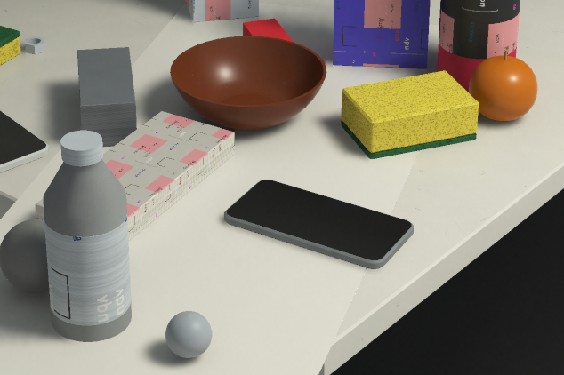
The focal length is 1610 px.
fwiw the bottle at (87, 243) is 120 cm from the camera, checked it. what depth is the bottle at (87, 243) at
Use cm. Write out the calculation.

Depth ≈ 120.0 cm (given)
No estimate is needed, so the answer is 120.0 cm.
